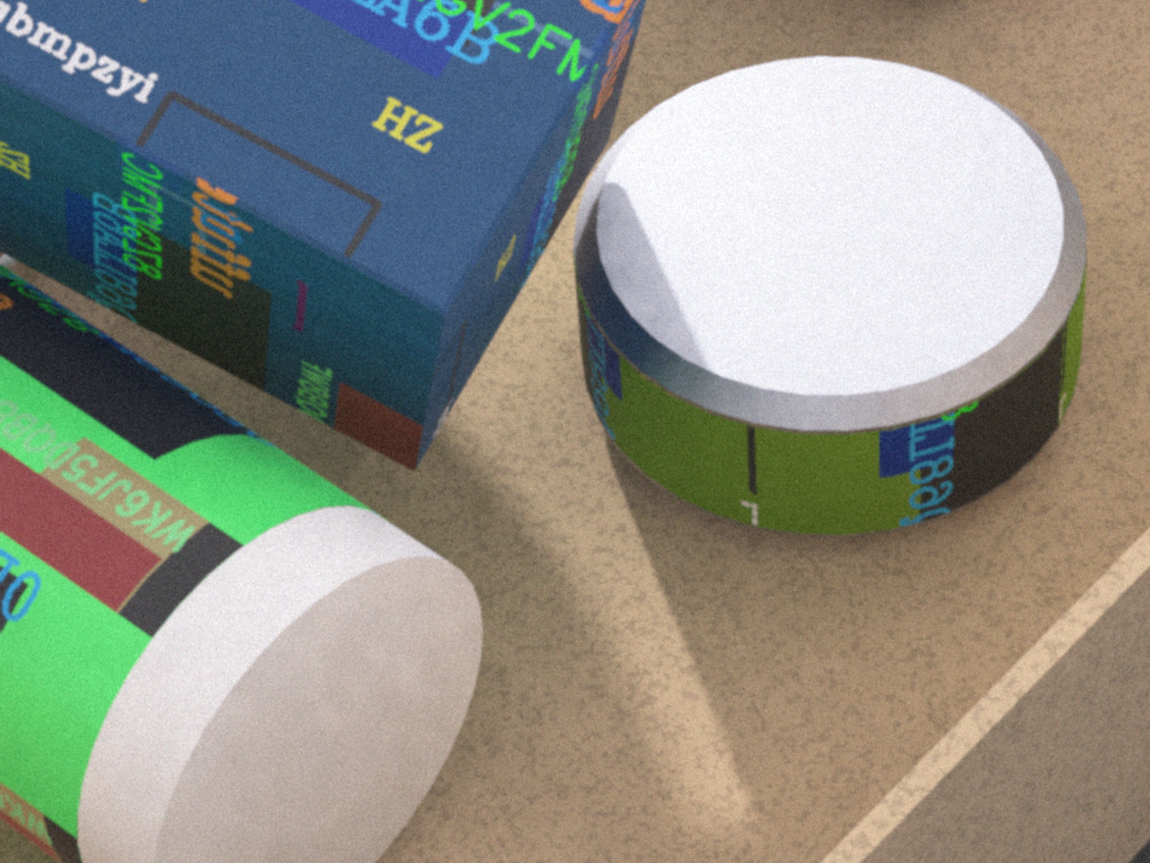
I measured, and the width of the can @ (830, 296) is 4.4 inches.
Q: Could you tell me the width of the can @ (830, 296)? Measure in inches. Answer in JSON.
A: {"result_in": 4.4}
